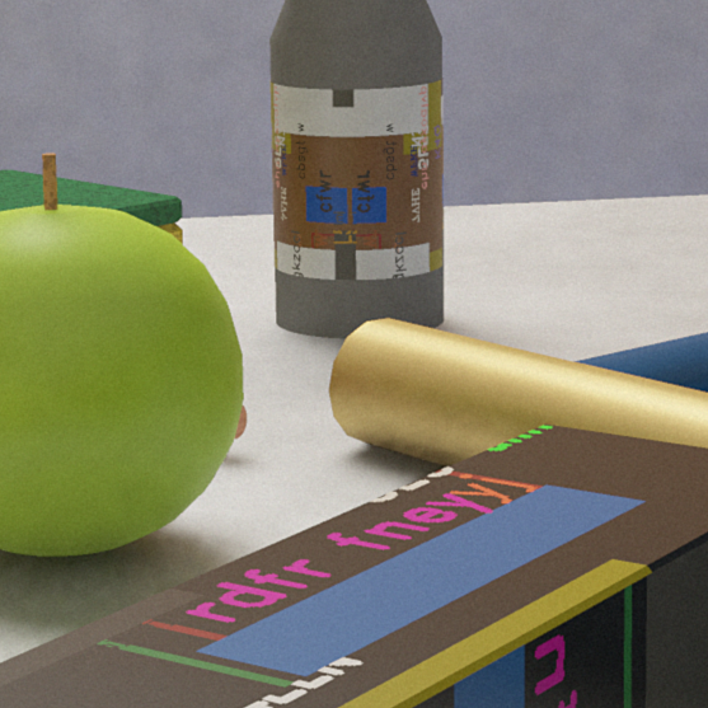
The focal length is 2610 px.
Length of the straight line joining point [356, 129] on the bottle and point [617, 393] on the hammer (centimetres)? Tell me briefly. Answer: It's about 17 centimetres.
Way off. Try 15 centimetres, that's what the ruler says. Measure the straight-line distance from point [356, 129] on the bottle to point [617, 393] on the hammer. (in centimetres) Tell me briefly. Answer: 15 centimetres
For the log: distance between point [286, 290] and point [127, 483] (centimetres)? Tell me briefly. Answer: 18.6 centimetres
